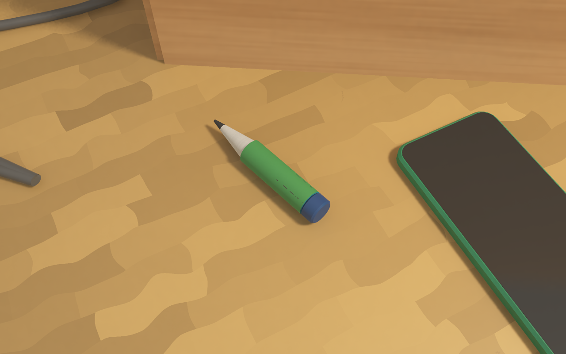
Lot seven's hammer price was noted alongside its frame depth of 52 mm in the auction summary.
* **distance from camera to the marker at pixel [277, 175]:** 295 mm
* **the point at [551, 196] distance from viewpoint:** 296 mm
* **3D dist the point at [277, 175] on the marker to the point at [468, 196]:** 102 mm
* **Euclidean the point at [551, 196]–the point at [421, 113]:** 88 mm
